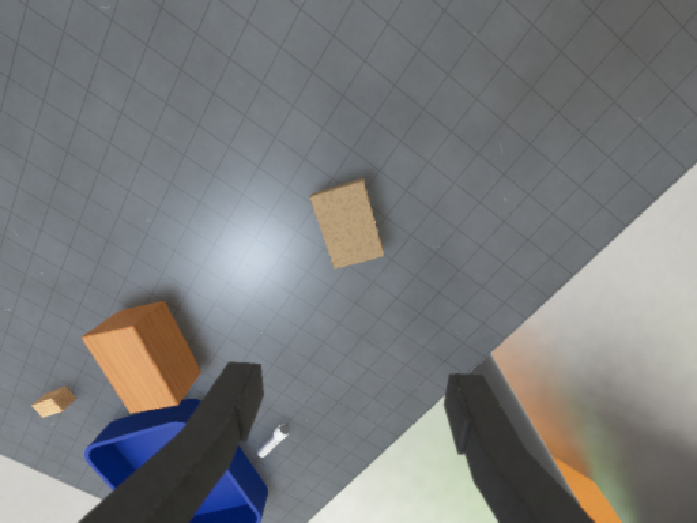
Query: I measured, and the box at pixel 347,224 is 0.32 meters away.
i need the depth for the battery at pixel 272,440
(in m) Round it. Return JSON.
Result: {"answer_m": 0.45}
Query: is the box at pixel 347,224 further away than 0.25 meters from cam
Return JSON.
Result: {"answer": true}
